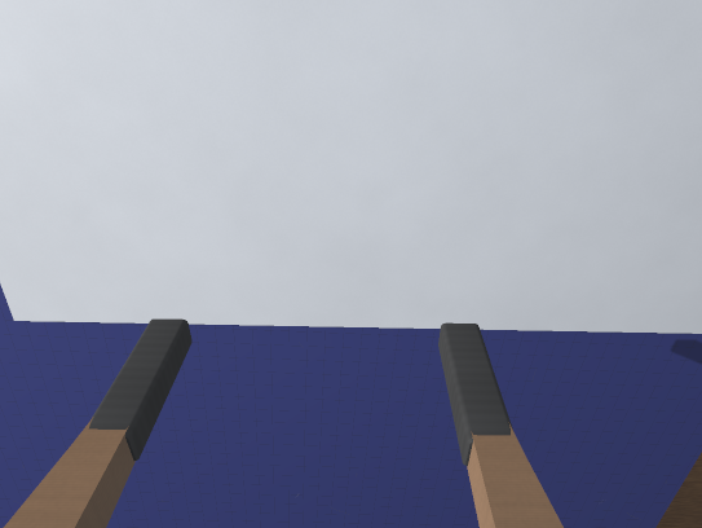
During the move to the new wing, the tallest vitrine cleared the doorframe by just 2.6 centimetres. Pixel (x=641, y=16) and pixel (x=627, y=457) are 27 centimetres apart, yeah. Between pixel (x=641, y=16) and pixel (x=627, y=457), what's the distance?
27 centimetres
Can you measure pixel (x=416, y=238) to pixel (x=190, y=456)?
20.6 centimetres
